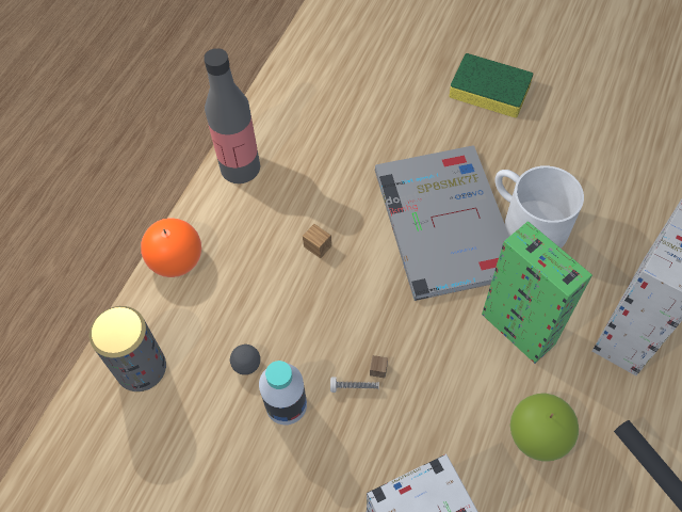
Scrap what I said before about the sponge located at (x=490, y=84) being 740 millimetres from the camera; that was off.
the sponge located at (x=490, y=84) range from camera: 1214 millimetres.
